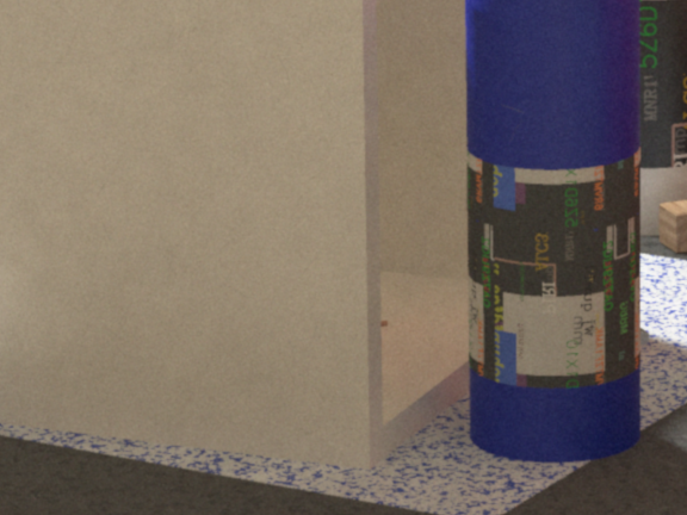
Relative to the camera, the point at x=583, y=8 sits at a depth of 3.01 meters.
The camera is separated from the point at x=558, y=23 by 3.01 meters.
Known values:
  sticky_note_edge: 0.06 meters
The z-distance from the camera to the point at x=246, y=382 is 3.09 meters.
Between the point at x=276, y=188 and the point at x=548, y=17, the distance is 0.16 meters.
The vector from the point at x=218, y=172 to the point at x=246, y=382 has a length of 0.11 meters.
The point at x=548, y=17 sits 3.01 meters from the camera.
